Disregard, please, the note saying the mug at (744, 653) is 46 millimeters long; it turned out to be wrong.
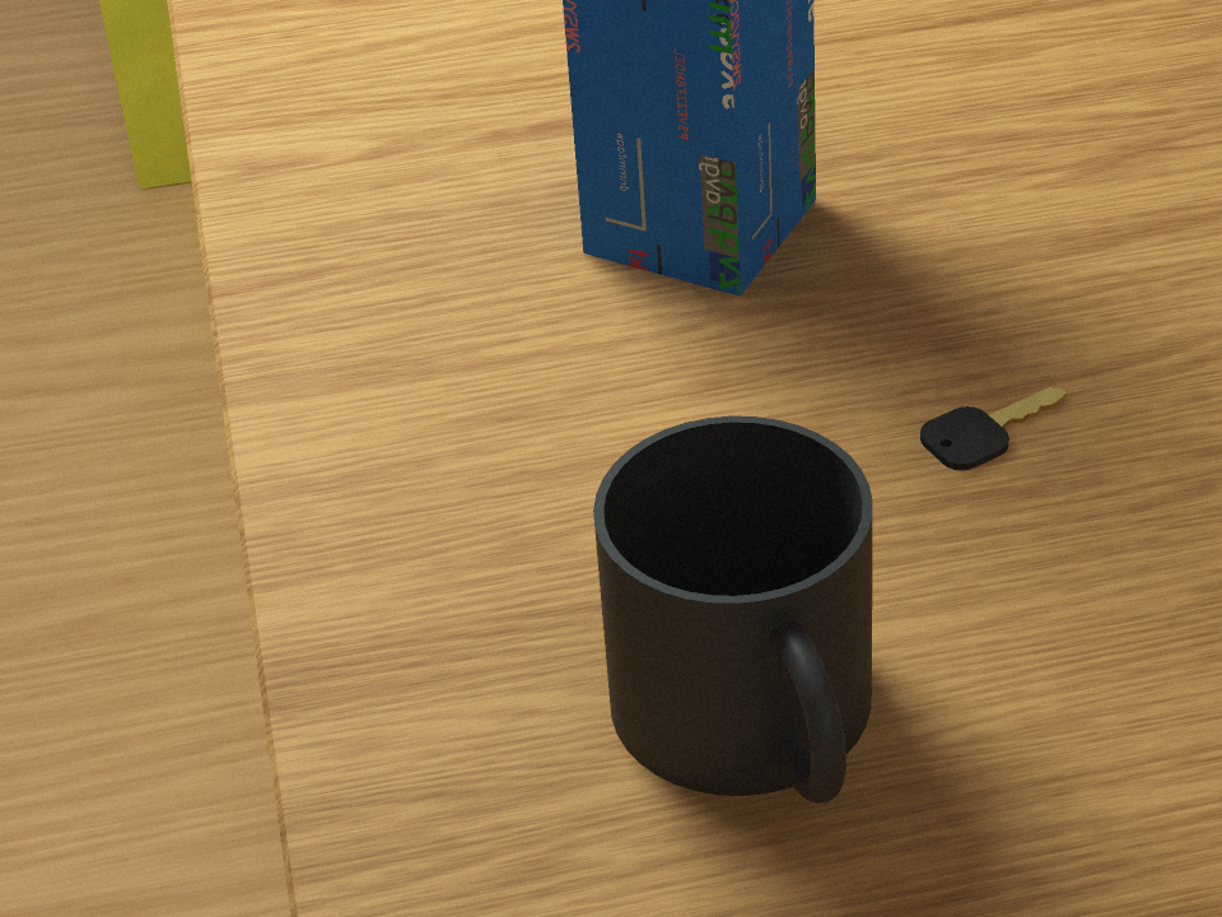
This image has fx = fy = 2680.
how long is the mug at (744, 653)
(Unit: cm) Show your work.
Distance ~ 80.3 cm
Edge pixels: (733, 417), (733, 795)
Span in pixels = 795 - 417 = 378 px
True span = distance * span in pixels / focal length = 80.3 * 378 / 2680 = 11.3 cm
